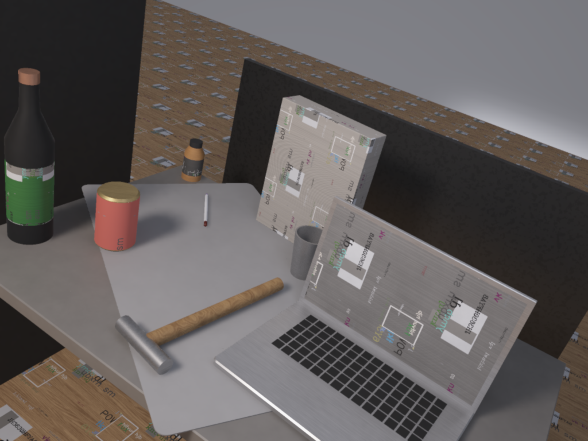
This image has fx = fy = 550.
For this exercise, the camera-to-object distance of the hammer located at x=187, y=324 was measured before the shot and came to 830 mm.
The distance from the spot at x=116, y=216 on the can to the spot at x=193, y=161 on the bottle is 350 mm.
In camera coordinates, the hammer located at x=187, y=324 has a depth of 830 mm.
